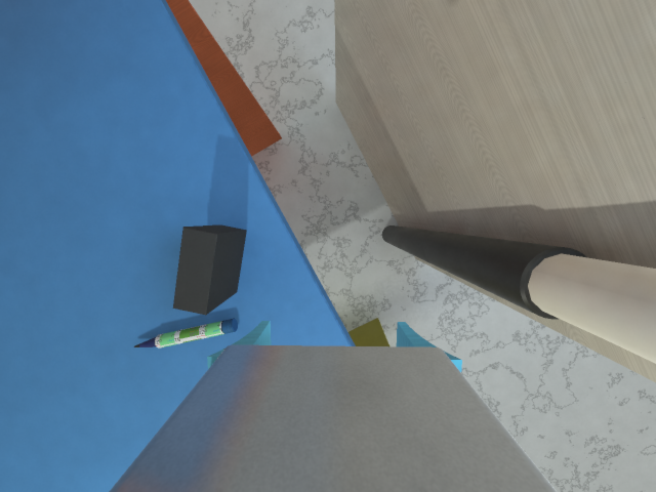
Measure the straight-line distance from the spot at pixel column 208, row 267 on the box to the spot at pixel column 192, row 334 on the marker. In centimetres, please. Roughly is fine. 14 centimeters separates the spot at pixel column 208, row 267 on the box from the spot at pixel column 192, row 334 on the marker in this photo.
14 centimeters
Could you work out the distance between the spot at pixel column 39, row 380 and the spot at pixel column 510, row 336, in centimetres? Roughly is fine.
about 170 centimeters
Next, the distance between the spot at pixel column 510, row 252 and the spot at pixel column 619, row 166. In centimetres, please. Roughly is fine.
about 14 centimeters
